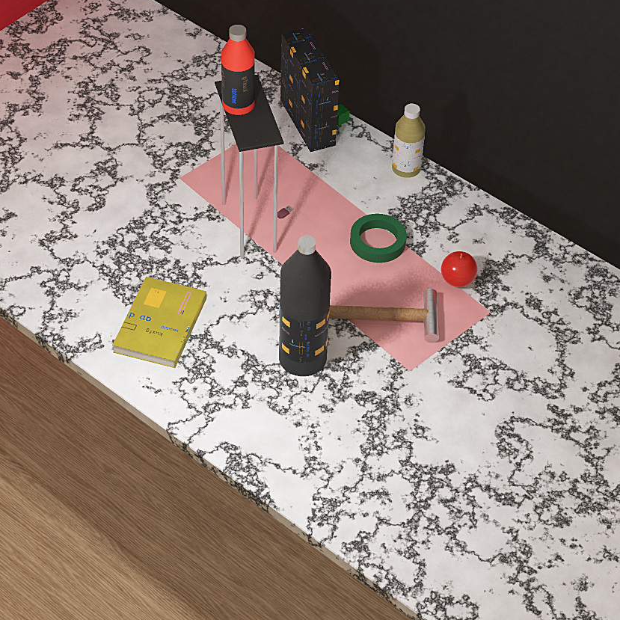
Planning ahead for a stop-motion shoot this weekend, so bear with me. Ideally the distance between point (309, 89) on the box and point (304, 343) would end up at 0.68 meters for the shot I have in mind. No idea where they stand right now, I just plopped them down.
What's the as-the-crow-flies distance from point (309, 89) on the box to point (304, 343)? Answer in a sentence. The distance from point (309, 89) on the box to point (304, 343) is 0.61 meters.
